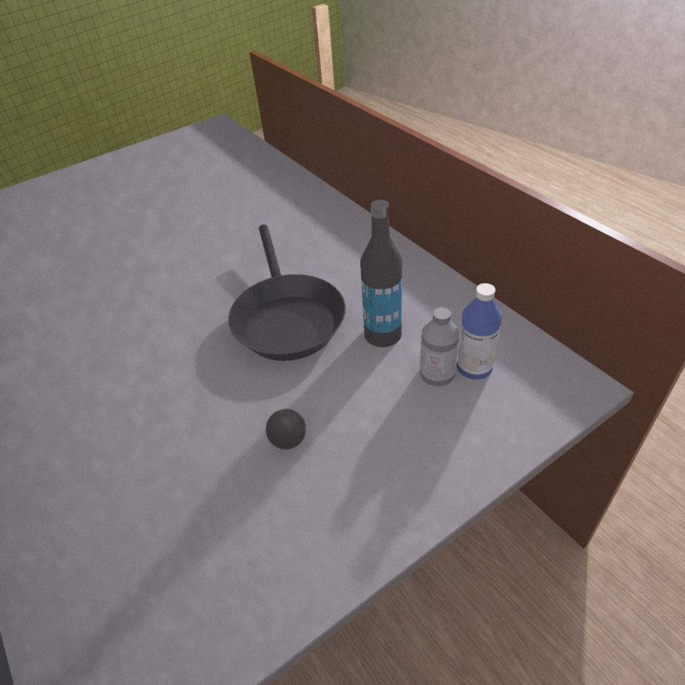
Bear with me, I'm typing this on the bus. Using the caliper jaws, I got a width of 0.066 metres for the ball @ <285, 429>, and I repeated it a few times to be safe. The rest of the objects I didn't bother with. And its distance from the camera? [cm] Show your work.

Physical size = 6.6 cm, as given
Edge pixels: (266, 429), (305, 429)
Apparent size = 305 - 266 = 39 px
Focal length ≈ 570 px
Depth = focal length * physical size / apparent size = 570 * 6.6 / 39 = 96.5 cm
